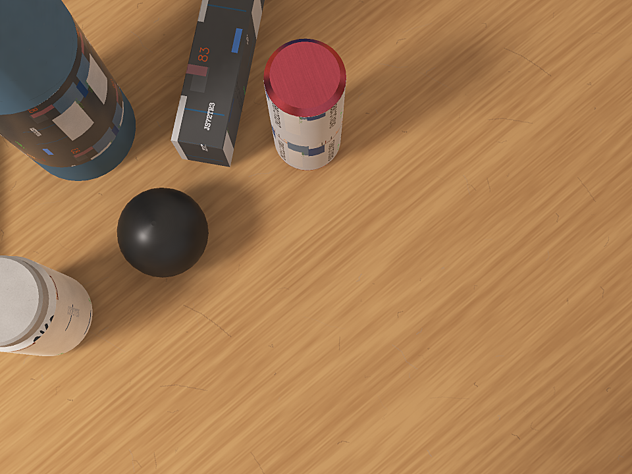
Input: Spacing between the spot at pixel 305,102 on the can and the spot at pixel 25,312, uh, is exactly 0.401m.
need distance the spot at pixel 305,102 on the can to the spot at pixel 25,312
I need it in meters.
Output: 0.401m
